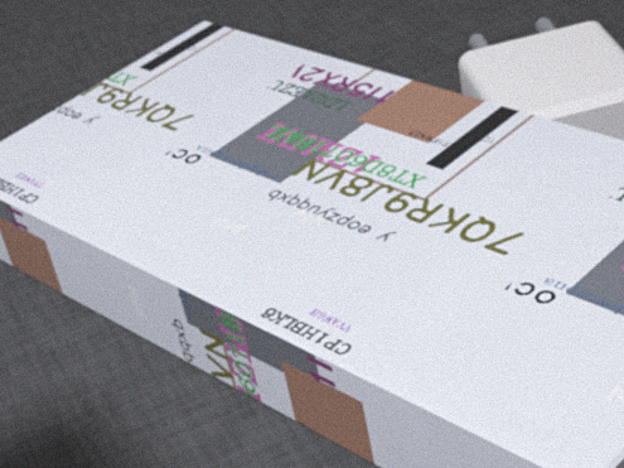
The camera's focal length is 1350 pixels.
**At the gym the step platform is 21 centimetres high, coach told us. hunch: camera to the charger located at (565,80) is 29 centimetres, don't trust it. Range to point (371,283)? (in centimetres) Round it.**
about 26 centimetres

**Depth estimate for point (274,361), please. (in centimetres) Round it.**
about 26 centimetres

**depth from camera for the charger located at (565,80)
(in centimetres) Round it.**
about 33 centimetres

